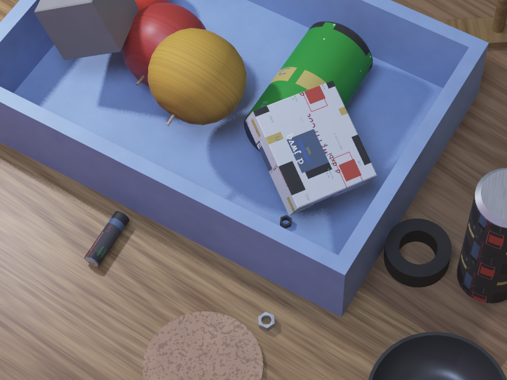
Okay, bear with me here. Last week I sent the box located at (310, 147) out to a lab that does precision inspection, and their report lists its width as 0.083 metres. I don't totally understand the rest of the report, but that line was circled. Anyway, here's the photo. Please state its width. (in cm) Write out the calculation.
Real span ≈ 8.3 cm (your figure)
No estimate is needed, so the answer is 8.3 cm.
